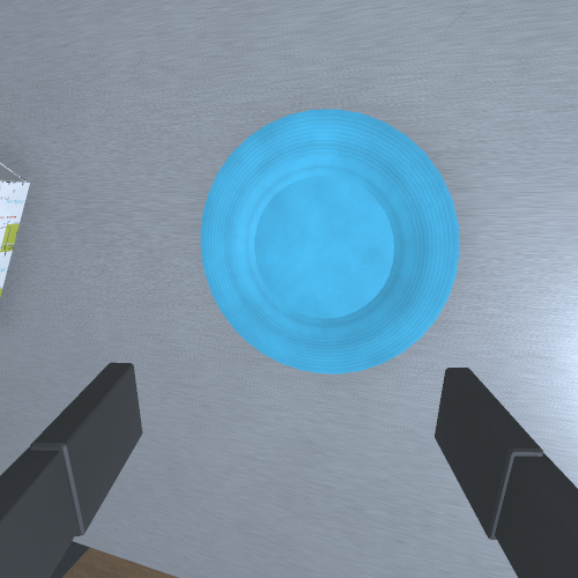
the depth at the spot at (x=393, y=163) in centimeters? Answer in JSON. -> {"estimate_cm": 22.7}
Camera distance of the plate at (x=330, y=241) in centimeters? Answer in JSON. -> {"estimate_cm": 25.9}
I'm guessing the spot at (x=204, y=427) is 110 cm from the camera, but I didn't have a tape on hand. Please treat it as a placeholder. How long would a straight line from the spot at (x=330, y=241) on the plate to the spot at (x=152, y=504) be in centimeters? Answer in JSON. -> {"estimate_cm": 34.2}
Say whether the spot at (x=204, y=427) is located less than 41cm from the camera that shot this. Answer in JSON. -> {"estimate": true}
